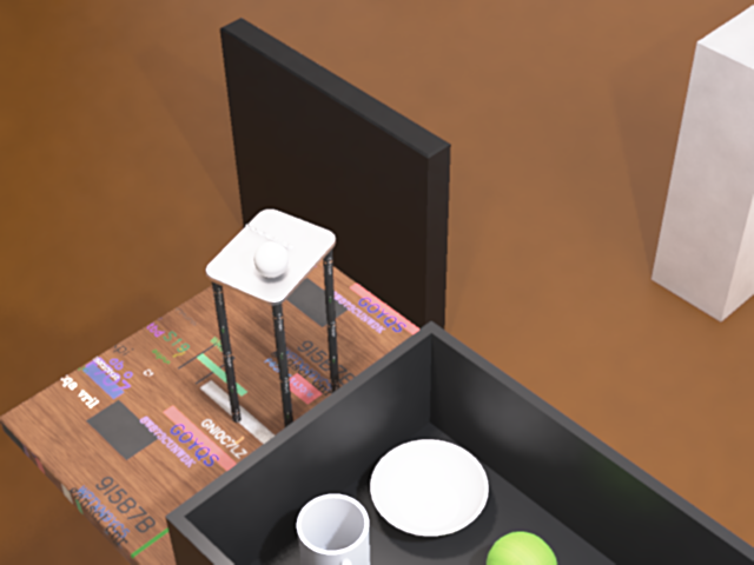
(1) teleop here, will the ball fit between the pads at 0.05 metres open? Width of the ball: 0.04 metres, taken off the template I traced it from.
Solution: yes
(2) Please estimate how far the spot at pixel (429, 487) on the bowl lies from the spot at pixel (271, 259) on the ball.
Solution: 0.38 metres
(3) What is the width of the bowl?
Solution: 0.14 metres
